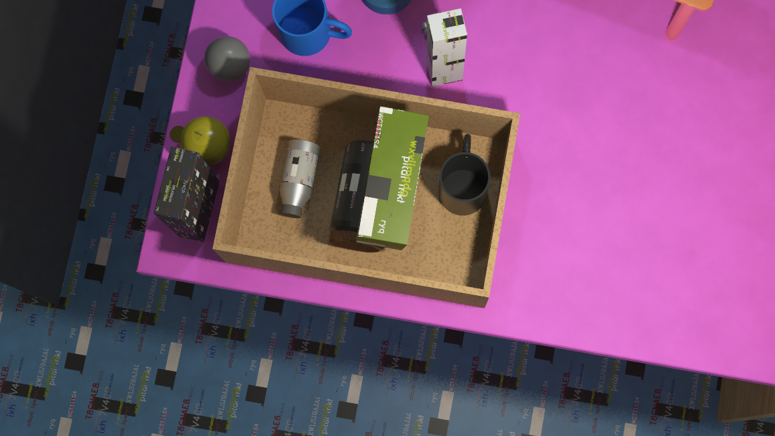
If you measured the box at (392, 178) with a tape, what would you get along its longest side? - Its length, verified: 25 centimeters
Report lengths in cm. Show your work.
True size ≈ 25.0 cm, as given
Answer: 25.0 cm
